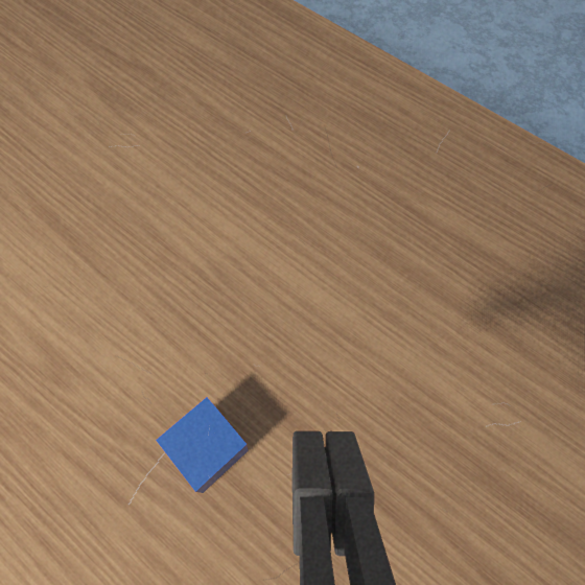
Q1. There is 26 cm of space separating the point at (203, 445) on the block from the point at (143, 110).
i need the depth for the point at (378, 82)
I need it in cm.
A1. about 37 cm

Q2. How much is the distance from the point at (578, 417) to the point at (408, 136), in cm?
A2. about 22.8 cm

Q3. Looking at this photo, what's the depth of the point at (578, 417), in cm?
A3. about 25.8 cm

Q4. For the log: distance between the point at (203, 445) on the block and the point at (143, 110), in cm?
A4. 26 cm

